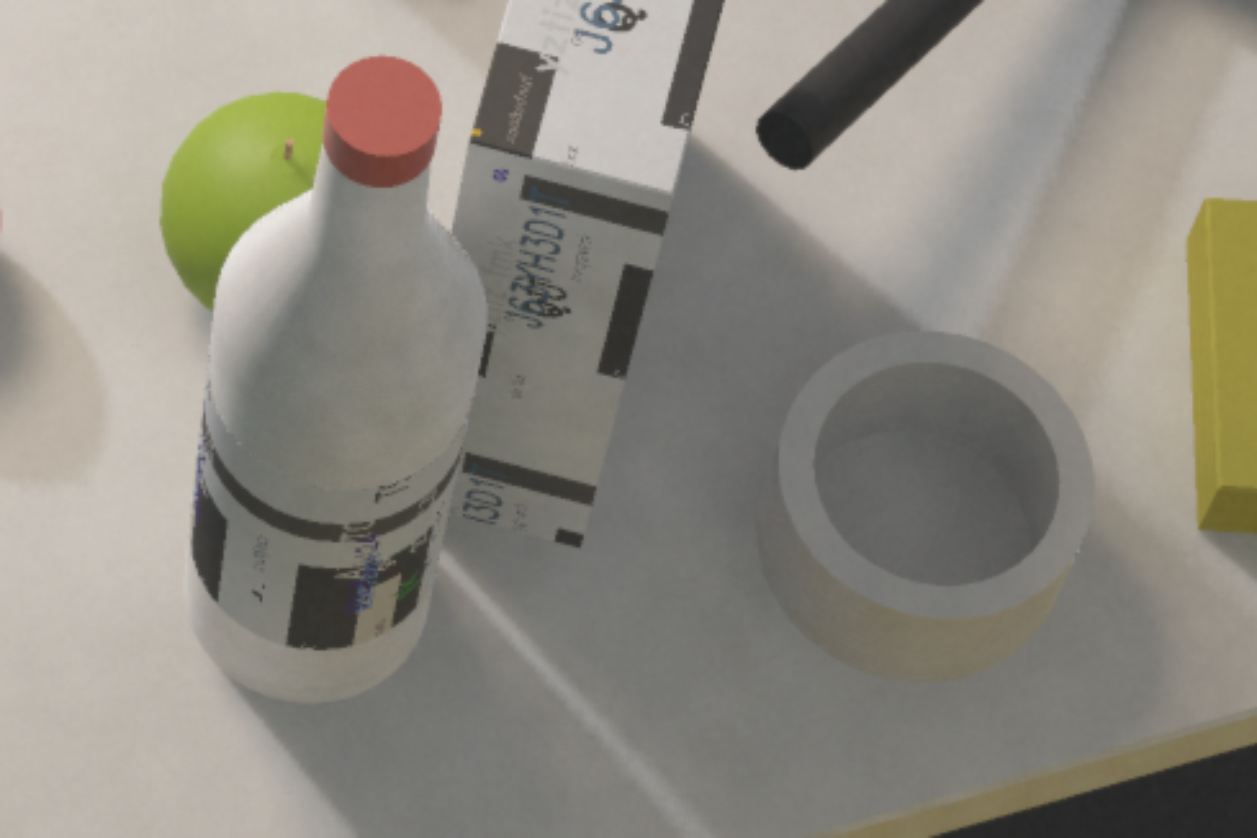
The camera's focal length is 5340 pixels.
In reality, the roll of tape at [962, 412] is 0.1m wide.
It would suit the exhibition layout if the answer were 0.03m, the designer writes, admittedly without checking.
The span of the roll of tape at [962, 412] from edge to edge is 0.1m.
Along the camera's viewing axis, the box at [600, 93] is 1.47m out.
